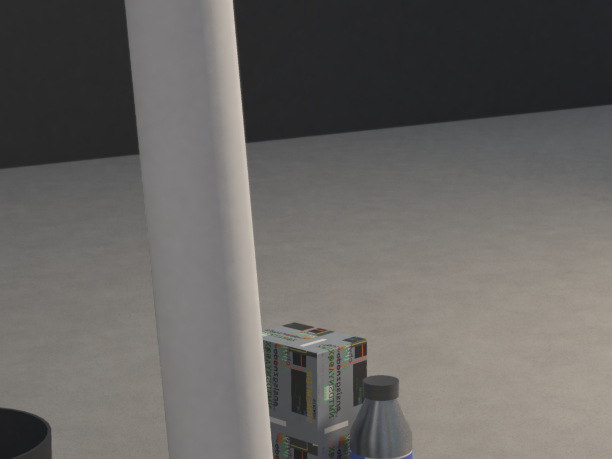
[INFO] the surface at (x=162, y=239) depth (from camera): 638 millimeters
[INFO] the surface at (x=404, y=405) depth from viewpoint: 1445 millimeters
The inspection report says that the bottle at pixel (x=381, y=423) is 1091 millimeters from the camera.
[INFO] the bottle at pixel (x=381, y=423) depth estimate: 1091 millimeters
